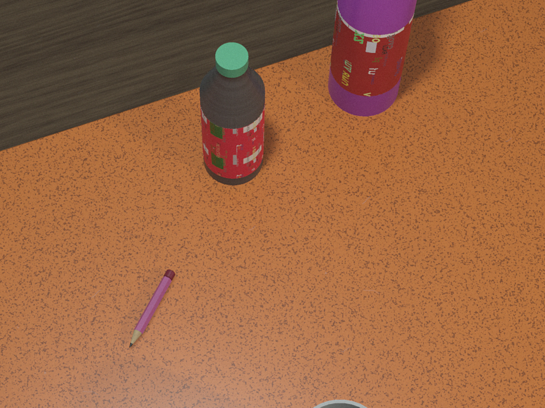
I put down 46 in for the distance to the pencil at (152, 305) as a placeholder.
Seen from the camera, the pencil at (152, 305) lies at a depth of 47.7 in.
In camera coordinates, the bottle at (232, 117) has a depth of 45.9 in.
